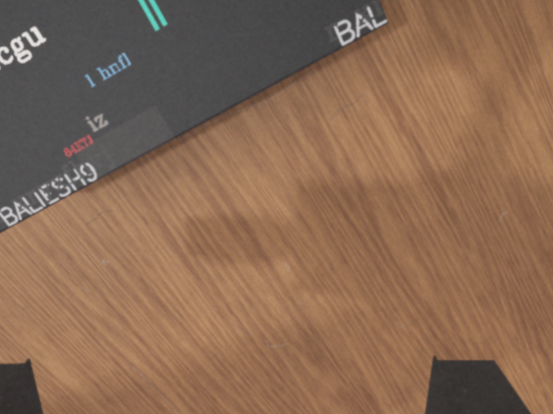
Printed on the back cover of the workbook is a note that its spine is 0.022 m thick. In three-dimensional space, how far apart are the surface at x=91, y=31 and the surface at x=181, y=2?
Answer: 0.027 m.
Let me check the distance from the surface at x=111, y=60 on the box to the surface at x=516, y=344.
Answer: 0.223 m.
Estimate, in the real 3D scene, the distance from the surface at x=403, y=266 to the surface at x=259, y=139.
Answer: 0.089 m.
